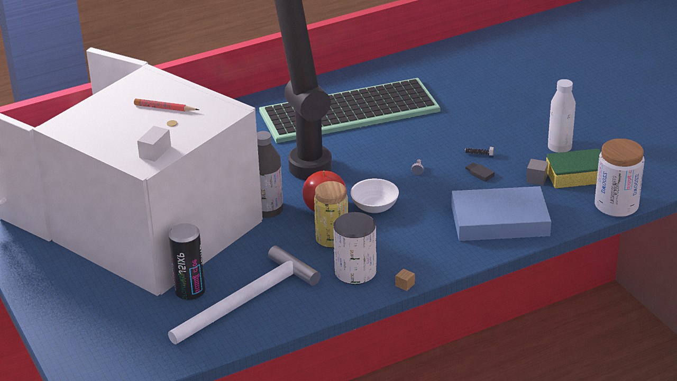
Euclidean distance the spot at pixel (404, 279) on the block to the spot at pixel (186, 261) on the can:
0.4m
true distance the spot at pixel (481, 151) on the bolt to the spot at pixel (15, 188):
0.9m
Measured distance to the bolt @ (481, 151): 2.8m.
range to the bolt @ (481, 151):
2.8m
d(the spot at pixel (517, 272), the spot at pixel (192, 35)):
2m
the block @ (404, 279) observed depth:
2.4m
